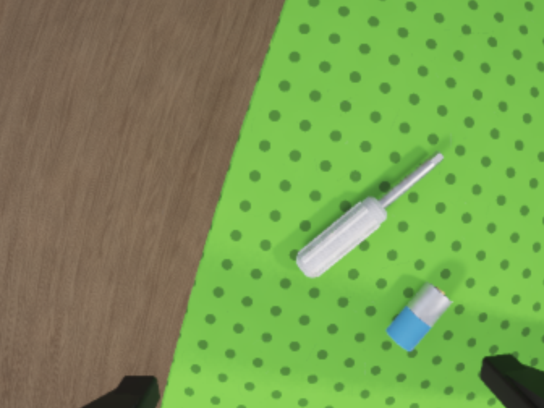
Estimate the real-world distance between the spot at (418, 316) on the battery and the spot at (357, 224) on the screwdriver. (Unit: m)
0.083 m
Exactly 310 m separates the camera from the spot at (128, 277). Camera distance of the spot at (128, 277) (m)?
About 1.212 m, going by the photo. Is 310 m a typo?
